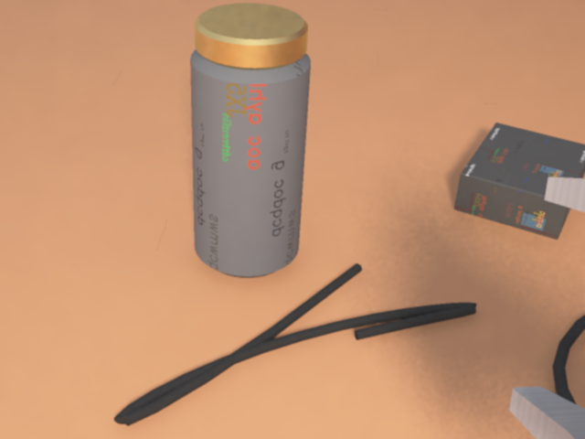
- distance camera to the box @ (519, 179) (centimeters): 50
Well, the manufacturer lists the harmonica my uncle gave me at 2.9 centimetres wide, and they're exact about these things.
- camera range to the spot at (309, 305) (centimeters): 42.4
